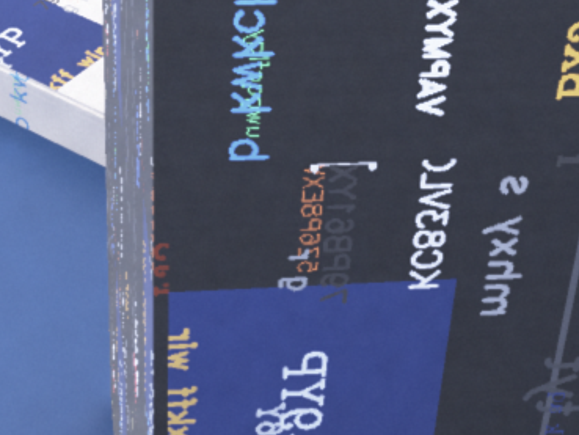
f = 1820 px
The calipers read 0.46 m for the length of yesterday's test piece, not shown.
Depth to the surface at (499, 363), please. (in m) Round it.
0.21 m
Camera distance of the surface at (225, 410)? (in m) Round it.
0.21 m
